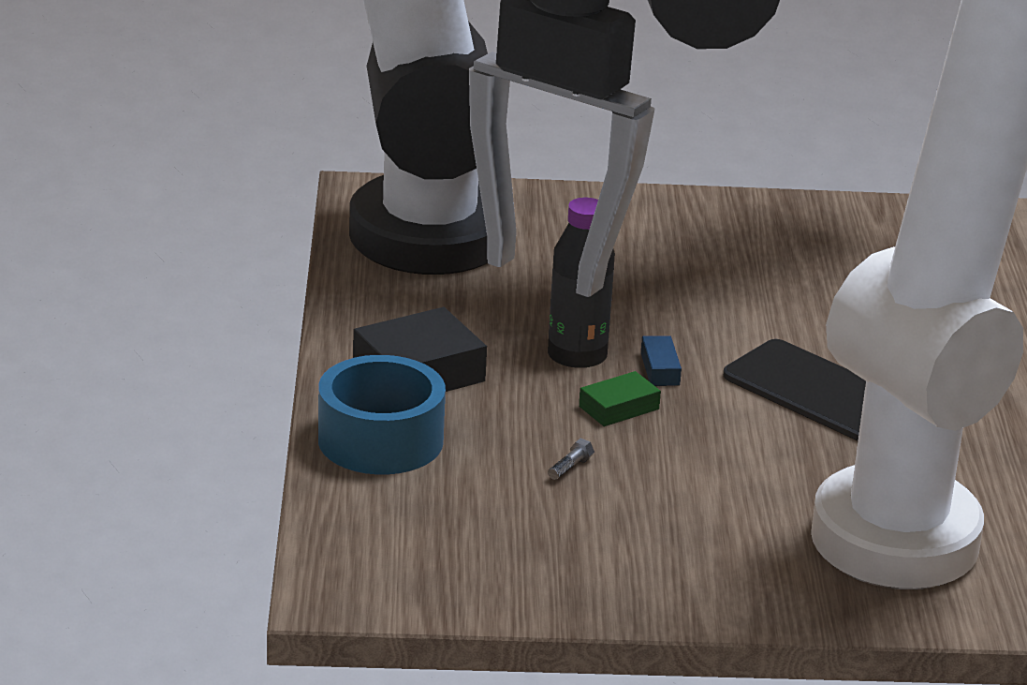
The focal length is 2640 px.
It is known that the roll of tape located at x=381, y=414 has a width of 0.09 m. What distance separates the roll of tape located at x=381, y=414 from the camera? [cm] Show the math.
Real span = 9.0 cm (from the question)
Edge pixels: (318, 414), (444, 414)
Apparent span = 444 − 318 = 126 px
Depth = focal length × real span / apparent span = 2640 × 9.0 / 126 = 188.6 cm
